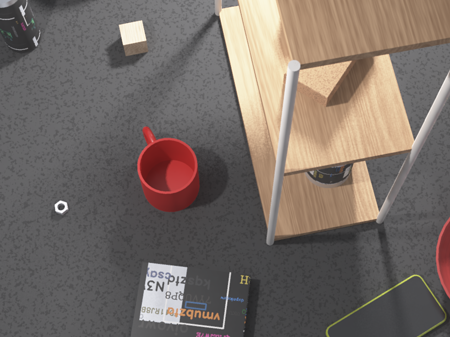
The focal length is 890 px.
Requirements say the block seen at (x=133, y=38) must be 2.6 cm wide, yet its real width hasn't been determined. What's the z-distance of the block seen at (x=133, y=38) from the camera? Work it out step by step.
Real span: about 3.3 cm
Edge pixels: (122, 40), (144, 36)
Span in the image = sqrt((144 - 122)^2 + (40 - 36)^2) = 22 px
Distance from the camera = focal length * real span / span in the image = 890 * 3.3 / 22 = 133.5 cm
